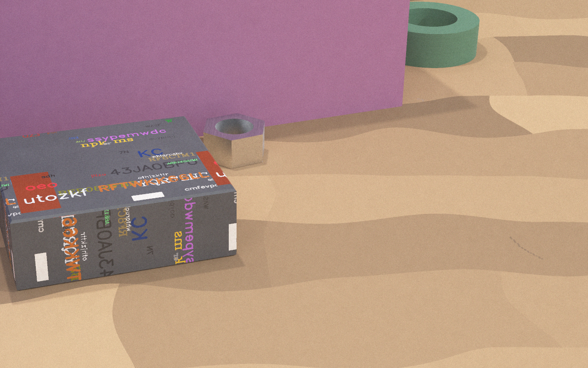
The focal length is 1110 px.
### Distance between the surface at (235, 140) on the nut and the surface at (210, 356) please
I get 0.138 metres.

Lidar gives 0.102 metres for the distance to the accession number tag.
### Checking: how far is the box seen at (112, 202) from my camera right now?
0.388 metres, roughly.

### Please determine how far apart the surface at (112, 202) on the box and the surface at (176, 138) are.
Around 0.057 metres.

